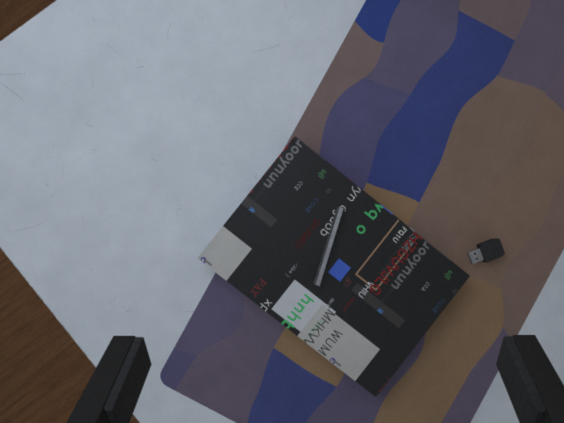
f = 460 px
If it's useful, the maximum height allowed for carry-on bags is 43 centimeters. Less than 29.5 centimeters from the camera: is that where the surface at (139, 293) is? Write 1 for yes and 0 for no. 0
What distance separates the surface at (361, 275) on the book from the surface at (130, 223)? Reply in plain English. It's about 22.3 centimeters.
